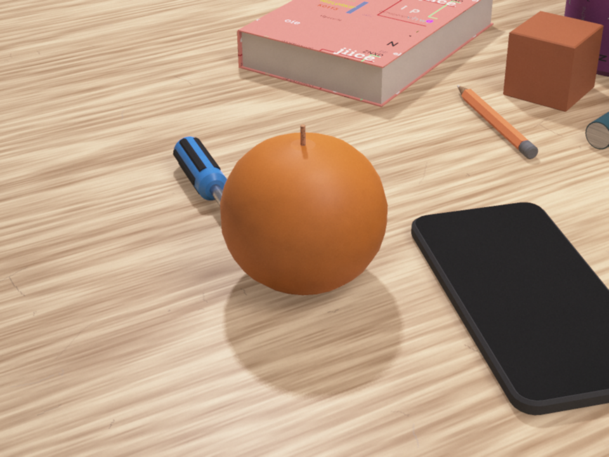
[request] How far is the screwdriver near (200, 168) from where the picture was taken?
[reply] 607 mm.
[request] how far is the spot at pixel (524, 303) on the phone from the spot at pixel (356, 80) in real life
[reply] 253 mm.
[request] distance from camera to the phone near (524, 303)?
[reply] 514 mm.
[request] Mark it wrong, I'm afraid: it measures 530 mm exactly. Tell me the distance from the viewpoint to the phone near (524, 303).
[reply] 530 mm.
